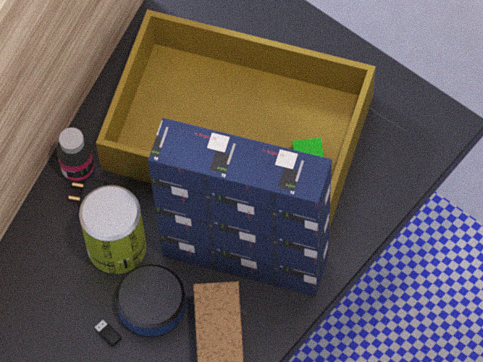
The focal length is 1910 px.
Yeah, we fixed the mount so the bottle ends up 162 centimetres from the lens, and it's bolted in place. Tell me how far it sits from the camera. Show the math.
Distance ≈ 162.0 cm (given)
Answer: 162.0 cm
